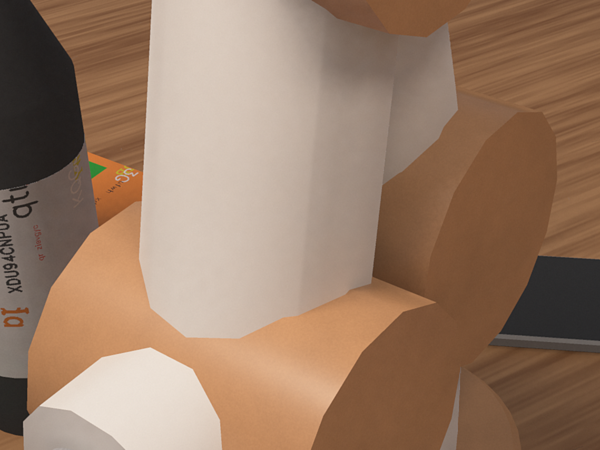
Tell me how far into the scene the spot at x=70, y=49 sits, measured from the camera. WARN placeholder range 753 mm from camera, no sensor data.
Depth: 1009 mm.
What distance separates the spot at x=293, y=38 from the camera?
392 mm, roughly.
